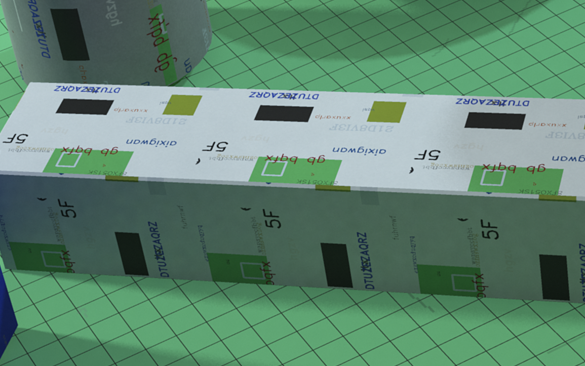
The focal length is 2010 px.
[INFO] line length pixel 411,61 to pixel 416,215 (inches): 4.8
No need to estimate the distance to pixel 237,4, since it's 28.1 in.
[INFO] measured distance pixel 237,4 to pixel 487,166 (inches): 7.2
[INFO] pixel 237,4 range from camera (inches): 28.1
